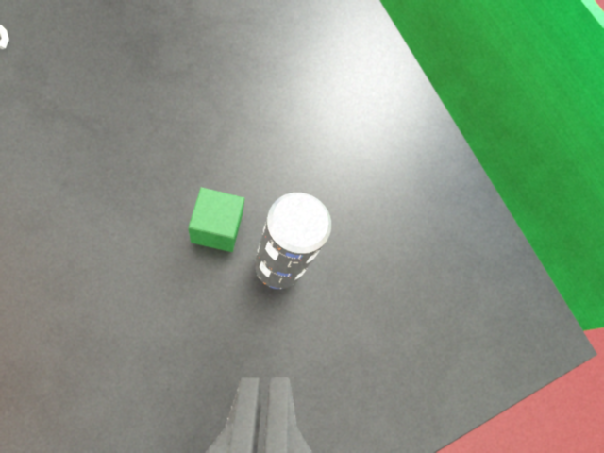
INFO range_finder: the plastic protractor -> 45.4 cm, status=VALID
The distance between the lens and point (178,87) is 51.8 cm.
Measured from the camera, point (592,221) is 60.3 cm away.
